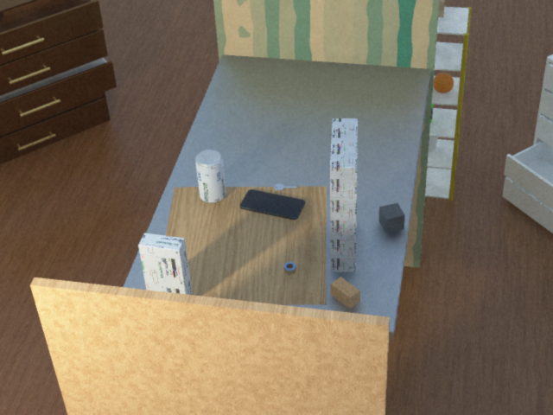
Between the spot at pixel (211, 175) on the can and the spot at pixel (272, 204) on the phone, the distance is 17 cm.
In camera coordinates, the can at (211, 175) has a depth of 242 cm.
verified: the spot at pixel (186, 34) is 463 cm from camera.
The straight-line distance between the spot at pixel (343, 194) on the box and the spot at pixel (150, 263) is 44 cm.
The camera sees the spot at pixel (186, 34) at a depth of 463 cm.
